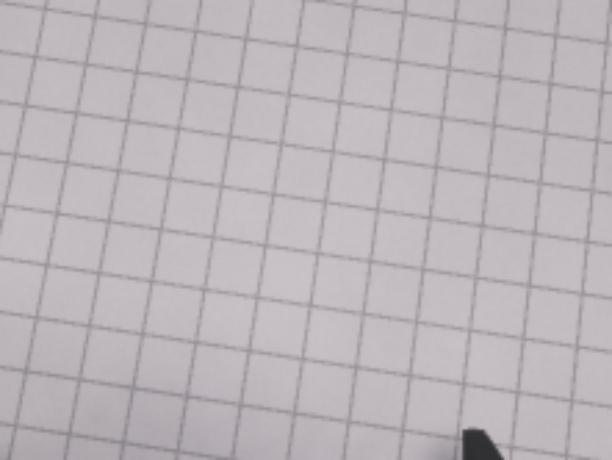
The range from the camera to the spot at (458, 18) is 7 inches.
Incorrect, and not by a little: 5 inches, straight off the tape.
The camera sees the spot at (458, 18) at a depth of 5 inches.
